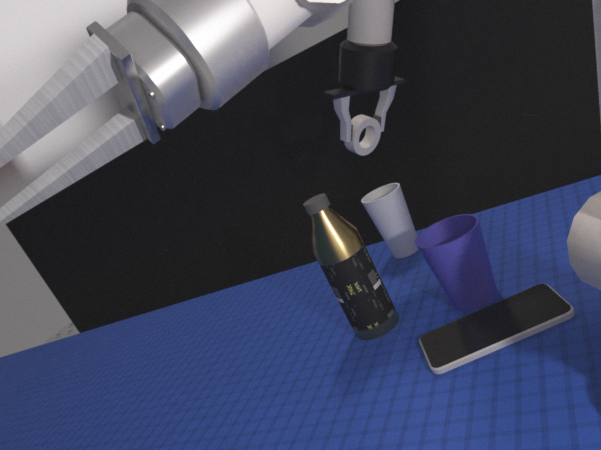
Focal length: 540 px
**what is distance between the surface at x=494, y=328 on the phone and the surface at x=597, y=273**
23 centimetres

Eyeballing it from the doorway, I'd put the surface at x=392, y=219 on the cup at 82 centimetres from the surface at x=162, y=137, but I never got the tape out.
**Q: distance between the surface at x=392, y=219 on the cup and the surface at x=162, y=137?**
80 centimetres

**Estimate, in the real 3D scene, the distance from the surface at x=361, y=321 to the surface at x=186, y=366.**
34 centimetres

